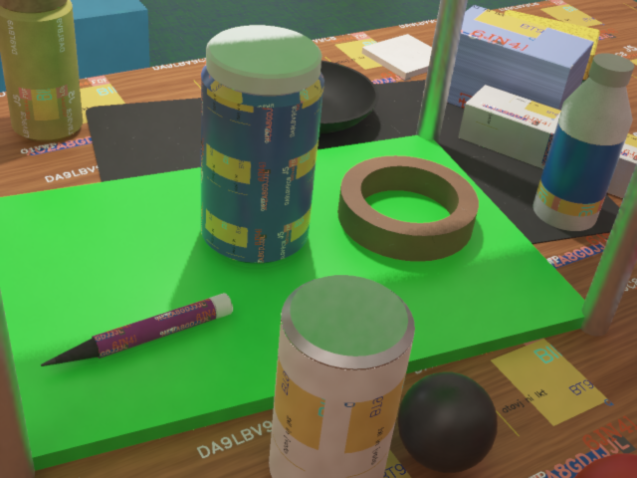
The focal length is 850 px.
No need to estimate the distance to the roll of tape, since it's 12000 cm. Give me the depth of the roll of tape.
About 61.2 cm, going by the photo. Is 12000 cm a typo?
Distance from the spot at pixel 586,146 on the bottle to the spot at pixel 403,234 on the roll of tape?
16.2 cm
